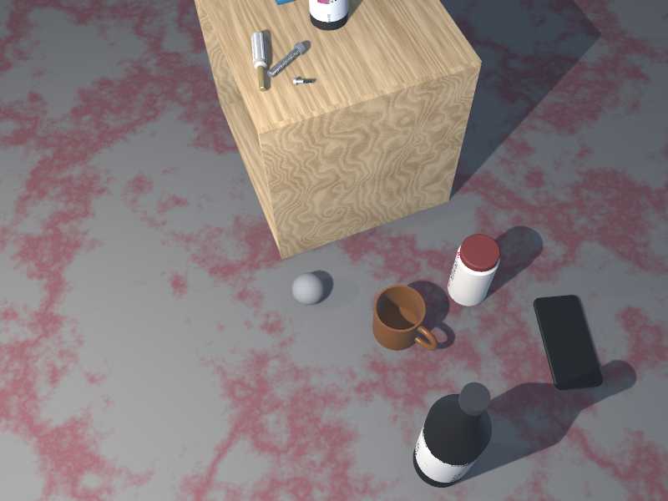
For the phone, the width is 7.4 cm.
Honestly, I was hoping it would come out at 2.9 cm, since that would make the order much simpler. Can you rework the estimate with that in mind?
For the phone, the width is 7.4 cm.
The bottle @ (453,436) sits 72.7 cm from the camera.
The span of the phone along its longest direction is 14.7 cm.
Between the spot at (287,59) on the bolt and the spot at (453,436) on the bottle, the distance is 51.1 cm.
